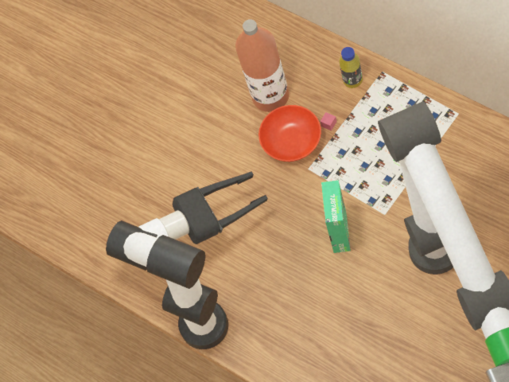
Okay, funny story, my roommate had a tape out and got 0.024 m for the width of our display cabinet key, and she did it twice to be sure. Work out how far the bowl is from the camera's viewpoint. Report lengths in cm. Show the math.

Physical size ~ 14.0 cm
Endpoints: (258, 133), (320, 133)
Size in pixels = 320 - 258 = 62 px
Focal length ~ 1390 px
Distance = focal length * physical size / size in pixels = 1390 * 14.0 / 62 = 313.9 cm
